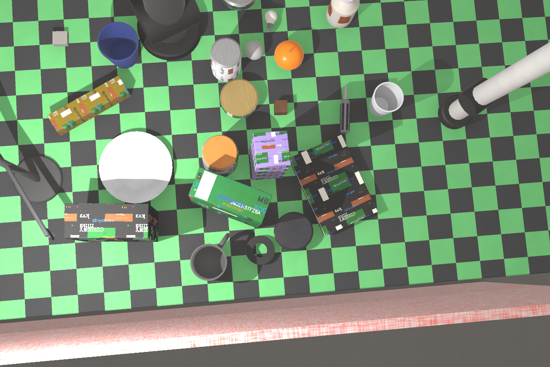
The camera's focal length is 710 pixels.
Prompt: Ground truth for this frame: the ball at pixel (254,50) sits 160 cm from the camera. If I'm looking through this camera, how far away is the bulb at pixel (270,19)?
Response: 163 cm

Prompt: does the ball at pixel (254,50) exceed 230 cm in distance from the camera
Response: No

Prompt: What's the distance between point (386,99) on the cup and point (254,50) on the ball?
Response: 32 cm

